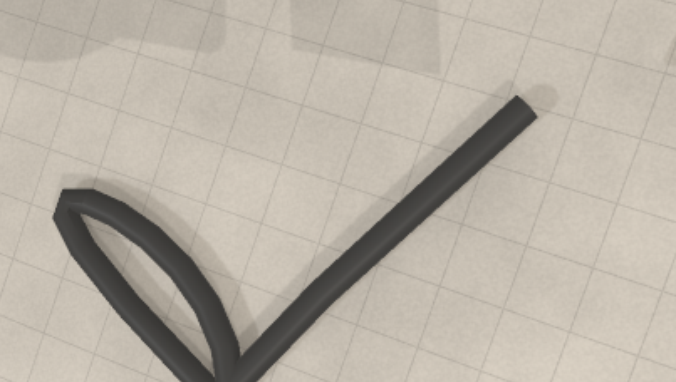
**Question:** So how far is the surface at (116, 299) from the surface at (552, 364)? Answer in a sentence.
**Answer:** It comes to 3.7 inches.

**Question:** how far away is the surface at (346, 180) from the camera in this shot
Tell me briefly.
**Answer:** Close to 9.1 inches.

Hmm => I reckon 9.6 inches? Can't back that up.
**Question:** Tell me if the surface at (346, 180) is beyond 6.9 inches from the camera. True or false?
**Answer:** true

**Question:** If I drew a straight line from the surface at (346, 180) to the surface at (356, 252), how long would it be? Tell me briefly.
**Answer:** About 0.7 inches.

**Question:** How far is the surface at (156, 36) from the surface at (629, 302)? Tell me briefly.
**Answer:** About 4.6 inches.

